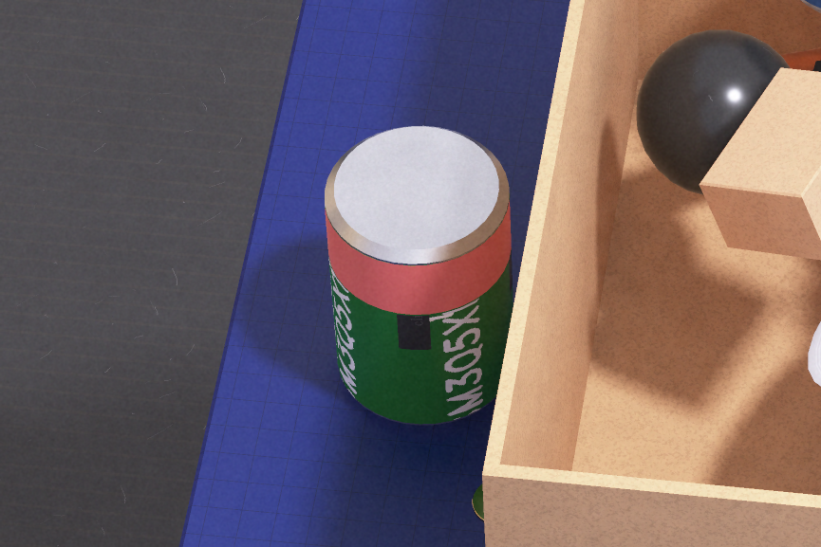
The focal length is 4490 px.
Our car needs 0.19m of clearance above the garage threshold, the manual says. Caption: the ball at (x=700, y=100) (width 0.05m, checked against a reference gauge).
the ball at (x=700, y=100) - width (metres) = 0.05
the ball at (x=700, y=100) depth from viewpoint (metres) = 1.41
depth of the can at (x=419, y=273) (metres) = 1.42
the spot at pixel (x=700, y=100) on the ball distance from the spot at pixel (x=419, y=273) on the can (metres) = 0.11
